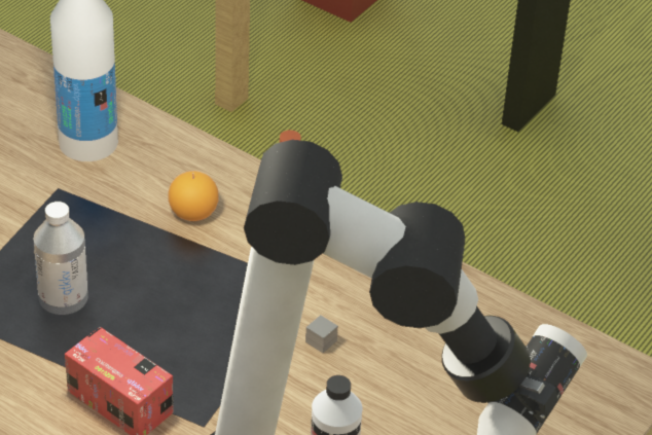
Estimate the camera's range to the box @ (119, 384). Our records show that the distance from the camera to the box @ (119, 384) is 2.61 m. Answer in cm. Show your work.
Depth = 261.0 cm (your figure)
So the depth is 261.0 cm.
